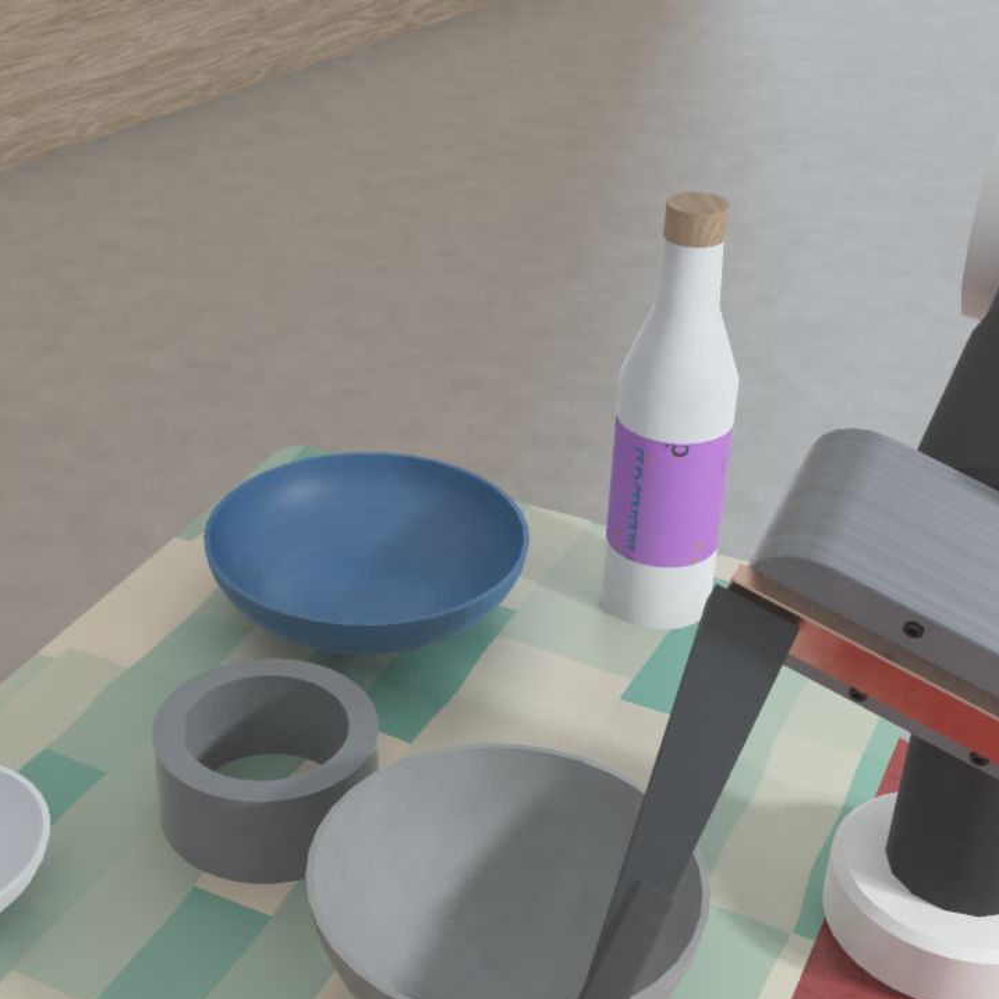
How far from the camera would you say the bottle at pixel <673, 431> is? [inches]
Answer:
32
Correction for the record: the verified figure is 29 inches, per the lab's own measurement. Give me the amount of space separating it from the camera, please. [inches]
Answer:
29
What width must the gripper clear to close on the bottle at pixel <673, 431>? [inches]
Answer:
2
